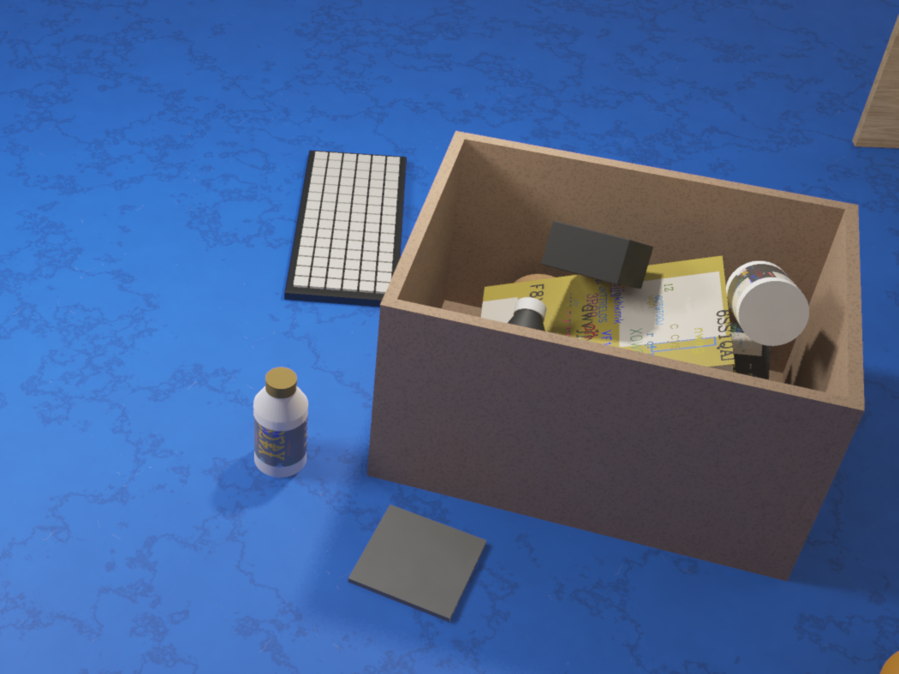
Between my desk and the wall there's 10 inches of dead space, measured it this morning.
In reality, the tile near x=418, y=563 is 3.8 inches wide.
